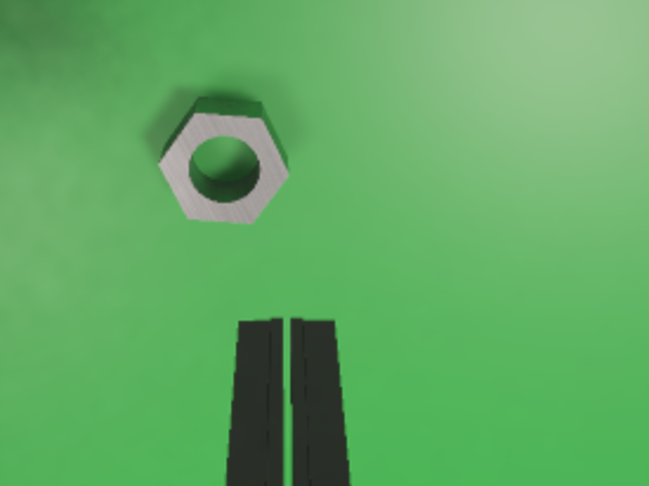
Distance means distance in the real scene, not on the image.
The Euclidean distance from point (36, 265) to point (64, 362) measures 1.1 in.
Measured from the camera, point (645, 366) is 9.9 in away.
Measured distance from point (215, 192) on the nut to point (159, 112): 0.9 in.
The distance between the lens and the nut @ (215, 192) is 8.2 in.
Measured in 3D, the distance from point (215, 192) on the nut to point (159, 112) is 0.9 in.
